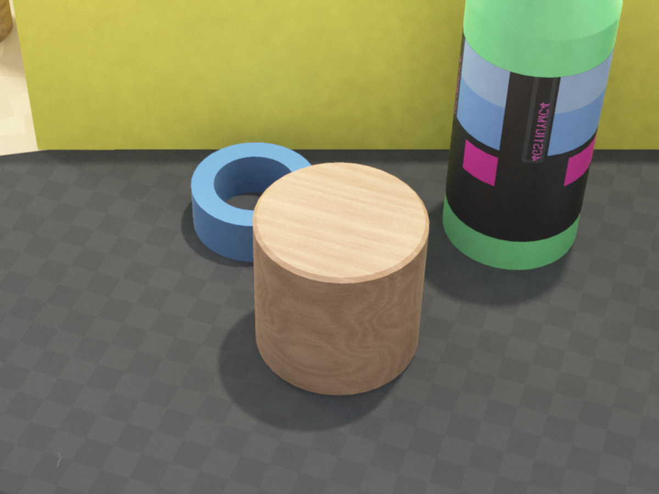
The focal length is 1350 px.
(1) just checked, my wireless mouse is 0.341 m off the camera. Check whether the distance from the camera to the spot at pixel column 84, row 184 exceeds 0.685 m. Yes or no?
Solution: No
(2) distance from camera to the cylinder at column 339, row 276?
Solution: 0.435 m
